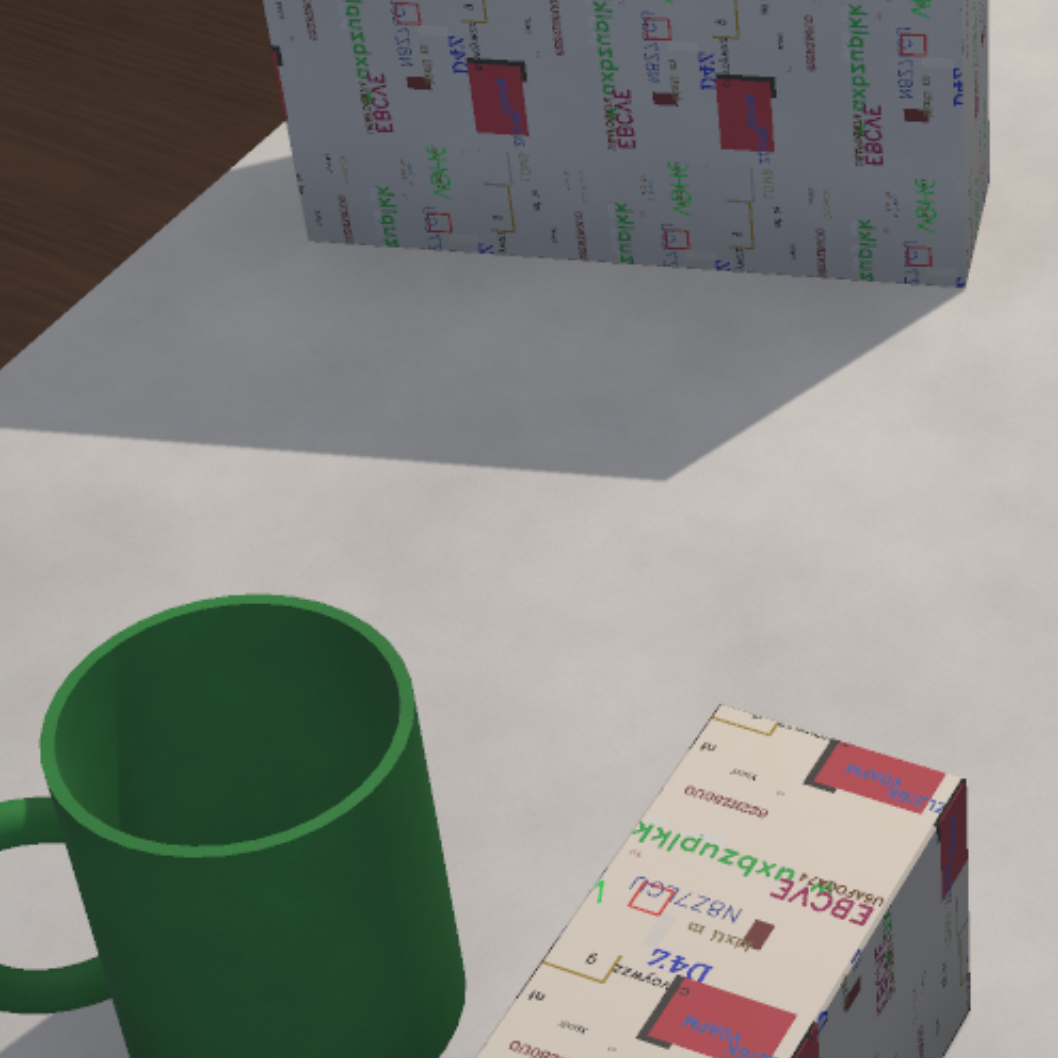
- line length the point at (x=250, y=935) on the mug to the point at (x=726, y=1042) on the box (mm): 108
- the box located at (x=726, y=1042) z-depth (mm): 650
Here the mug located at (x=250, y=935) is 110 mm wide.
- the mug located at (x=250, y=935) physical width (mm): 110
